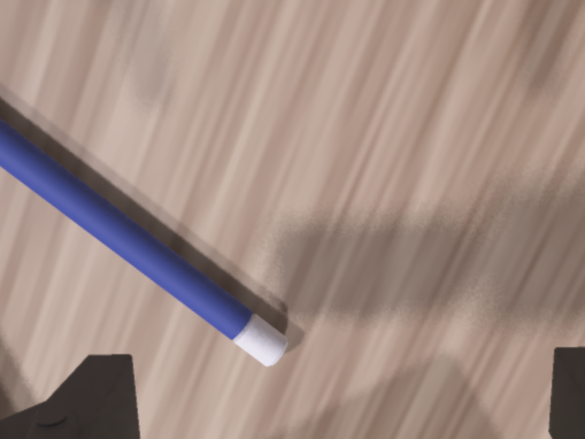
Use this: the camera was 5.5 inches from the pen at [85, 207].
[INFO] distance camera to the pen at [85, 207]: 5.5 inches
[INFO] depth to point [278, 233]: 5.8 inches
